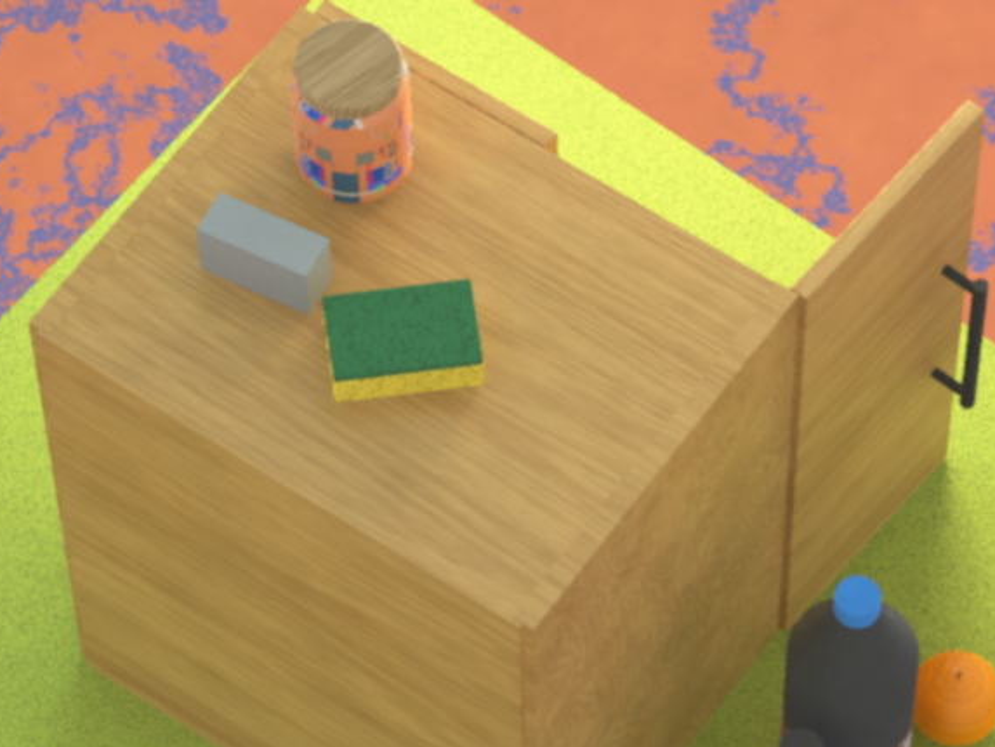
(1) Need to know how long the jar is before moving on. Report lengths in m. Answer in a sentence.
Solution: The true length of the jar, not its pixel size, is 0.12 m.
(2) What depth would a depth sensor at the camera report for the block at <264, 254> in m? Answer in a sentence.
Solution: The block at <264, 254> is at a depth of 3.64 m.
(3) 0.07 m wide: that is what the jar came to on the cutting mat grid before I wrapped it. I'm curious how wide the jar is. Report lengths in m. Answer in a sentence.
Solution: The width across the jar works out to 0.07 m.
